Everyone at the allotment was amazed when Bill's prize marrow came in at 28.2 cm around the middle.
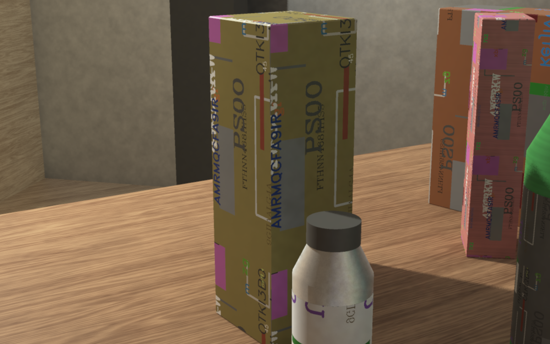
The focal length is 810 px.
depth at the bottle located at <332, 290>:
42.6 cm.
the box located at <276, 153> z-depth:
47 cm.
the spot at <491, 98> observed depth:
61.3 cm.
